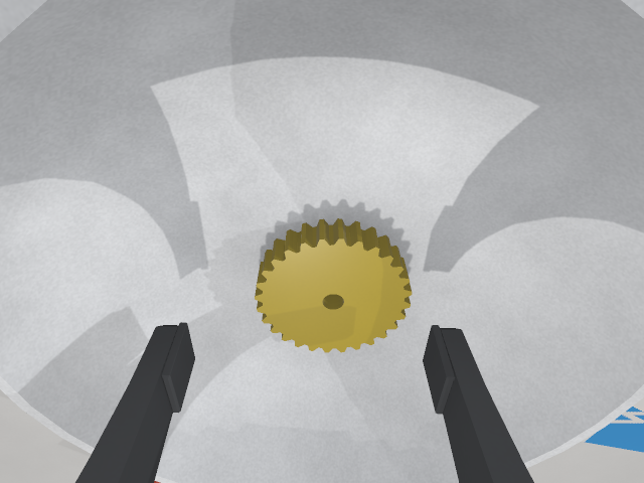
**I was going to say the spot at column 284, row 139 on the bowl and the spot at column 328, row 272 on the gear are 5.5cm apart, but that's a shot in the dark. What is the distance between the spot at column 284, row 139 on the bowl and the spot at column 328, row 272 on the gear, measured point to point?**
Measured point to point, the spot at column 284, row 139 on the bowl and the spot at column 328, row 272 on the gear are 3.7cm apart.

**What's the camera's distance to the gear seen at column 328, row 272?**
The depth at the gear seen at column 328, row 272 is 11.7cm.

